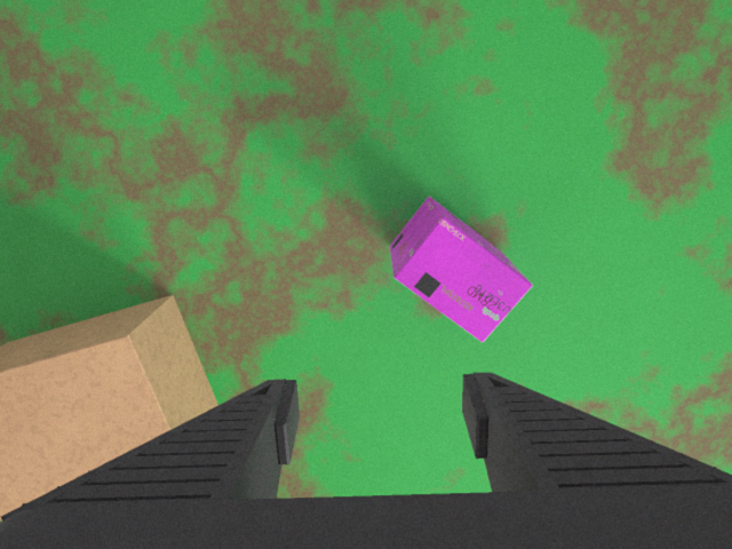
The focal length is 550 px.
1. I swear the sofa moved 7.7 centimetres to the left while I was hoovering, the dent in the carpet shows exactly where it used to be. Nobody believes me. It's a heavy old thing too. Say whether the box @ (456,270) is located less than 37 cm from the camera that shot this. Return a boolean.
true
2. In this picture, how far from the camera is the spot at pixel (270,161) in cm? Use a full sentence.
The spot at pixel (270,161) has a depth from the camera of 35.9 cm.
